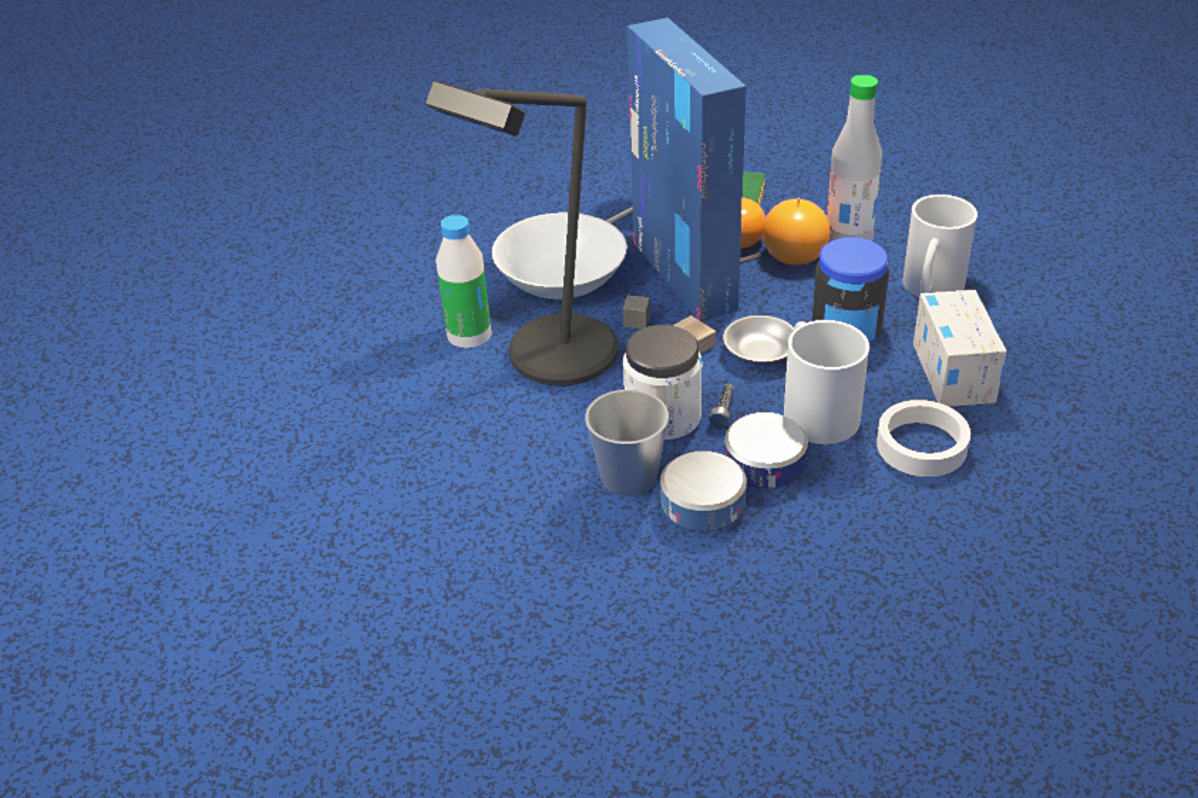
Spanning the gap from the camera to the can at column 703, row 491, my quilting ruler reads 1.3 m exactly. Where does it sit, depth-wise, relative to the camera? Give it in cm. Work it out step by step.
Distance from the camera = 130.0 cm (your figure)
No estimate is needed, so the answer is 130.0 cm.
